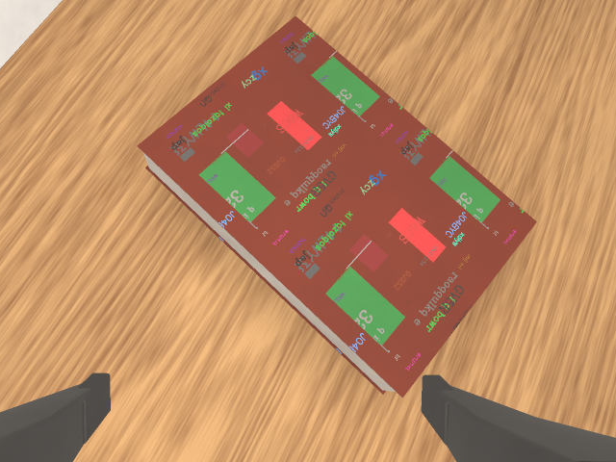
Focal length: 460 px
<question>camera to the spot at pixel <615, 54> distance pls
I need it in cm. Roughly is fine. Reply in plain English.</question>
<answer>38 cm.</answer>
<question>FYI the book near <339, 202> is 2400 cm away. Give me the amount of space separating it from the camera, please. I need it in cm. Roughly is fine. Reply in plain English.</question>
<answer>I think there's been a mix-up: it looks like 27 cm, not 2400 cm.</answer>
